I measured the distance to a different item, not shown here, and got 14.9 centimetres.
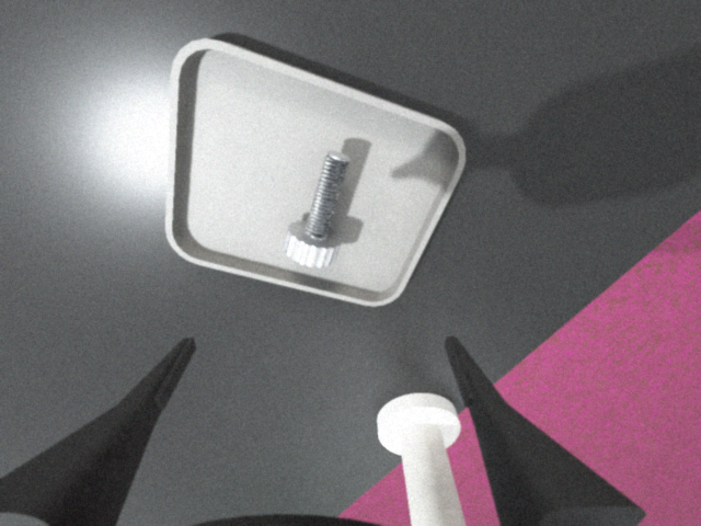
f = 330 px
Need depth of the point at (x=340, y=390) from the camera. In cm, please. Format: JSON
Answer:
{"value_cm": 34.7}
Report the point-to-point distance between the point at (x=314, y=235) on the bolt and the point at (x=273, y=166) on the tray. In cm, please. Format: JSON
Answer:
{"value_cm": 5.4}
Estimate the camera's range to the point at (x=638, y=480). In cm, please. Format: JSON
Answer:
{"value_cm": 181.5}
